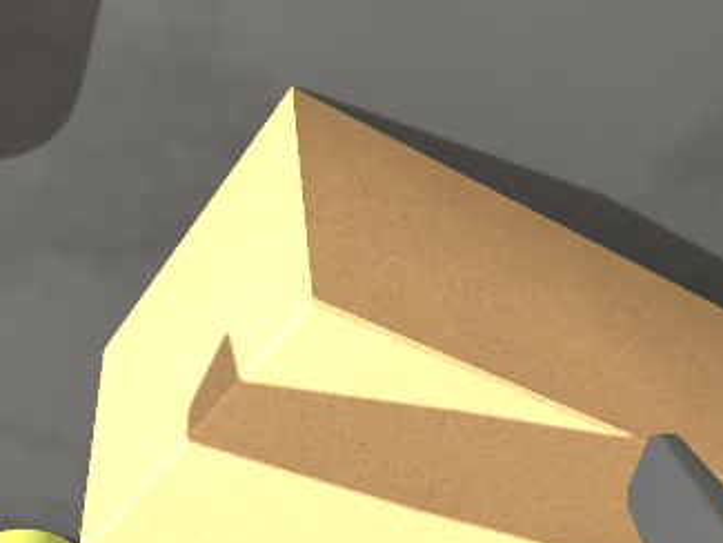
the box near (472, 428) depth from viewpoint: 16.3 centimeters
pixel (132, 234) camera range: 20.3 centimeters
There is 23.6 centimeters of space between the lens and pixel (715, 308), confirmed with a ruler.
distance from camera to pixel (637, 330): 20.1 centimeters
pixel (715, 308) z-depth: 23.6 centimeters
